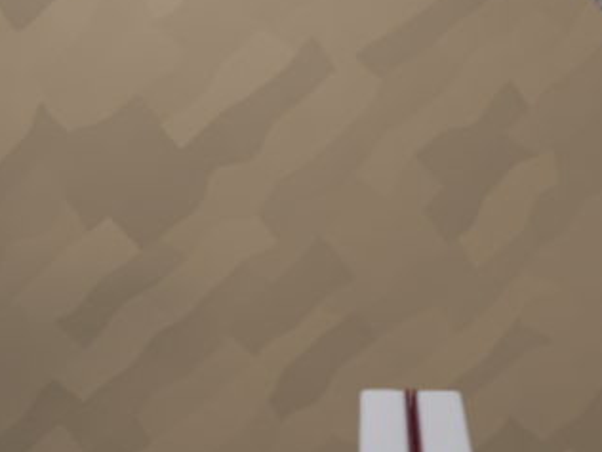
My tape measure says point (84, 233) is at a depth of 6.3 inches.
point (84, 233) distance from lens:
6.3 inches
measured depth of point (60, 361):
6.4 inches
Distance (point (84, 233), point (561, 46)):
5.7 inches
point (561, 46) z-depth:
6.1 inches
